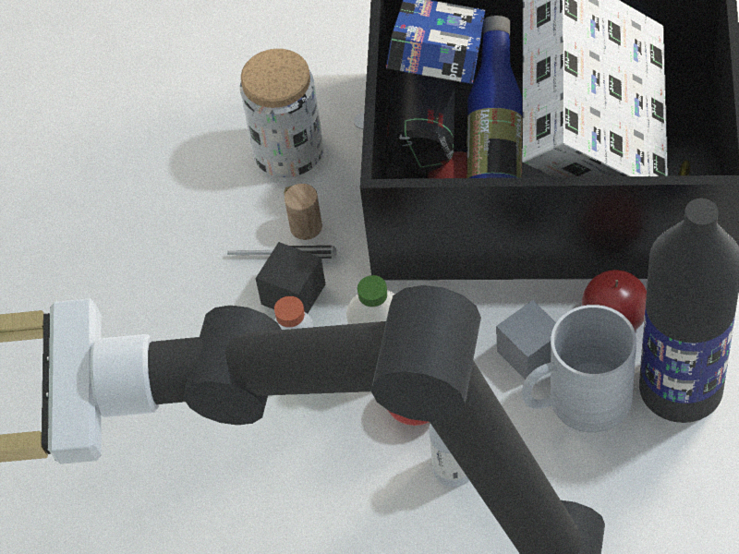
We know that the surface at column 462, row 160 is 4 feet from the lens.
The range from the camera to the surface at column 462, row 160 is 4 feet.
